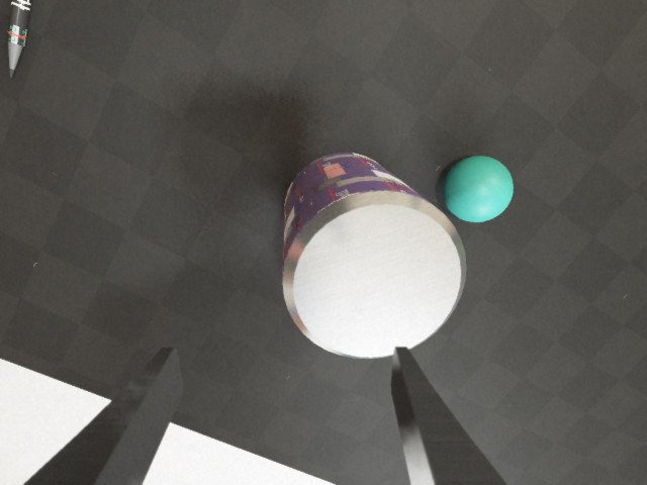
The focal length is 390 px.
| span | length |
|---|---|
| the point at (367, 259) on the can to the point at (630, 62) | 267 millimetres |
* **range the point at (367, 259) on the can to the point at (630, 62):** 267 millimetres
